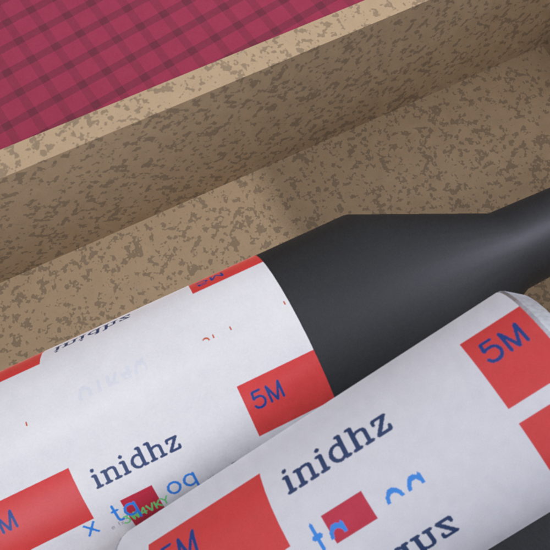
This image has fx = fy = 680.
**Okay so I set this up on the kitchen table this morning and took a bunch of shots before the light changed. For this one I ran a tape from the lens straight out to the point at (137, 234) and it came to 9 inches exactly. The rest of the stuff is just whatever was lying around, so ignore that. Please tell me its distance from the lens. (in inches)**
9 inches.

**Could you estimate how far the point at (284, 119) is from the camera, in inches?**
Approx. 8.4 inches.

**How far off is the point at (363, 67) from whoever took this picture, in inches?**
Approx. 8.2 inches.

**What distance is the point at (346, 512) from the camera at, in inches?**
Approx. 4.8 inches.

